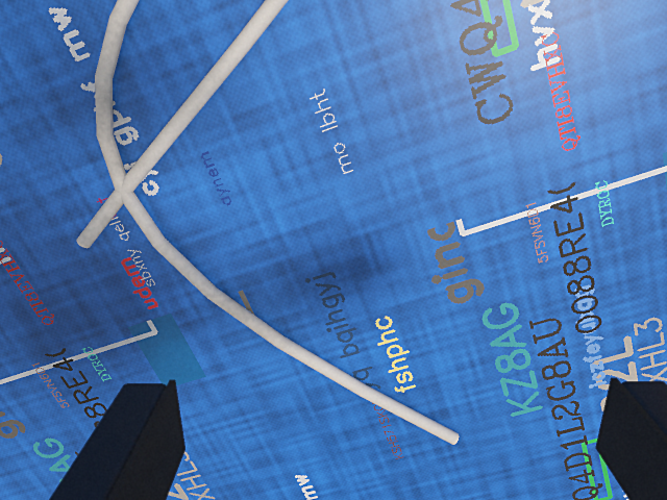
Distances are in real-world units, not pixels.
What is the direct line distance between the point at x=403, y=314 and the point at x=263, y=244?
Approx. 7.1 cm.

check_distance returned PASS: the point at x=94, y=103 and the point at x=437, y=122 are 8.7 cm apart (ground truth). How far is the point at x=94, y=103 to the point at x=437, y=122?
8.7 cm.

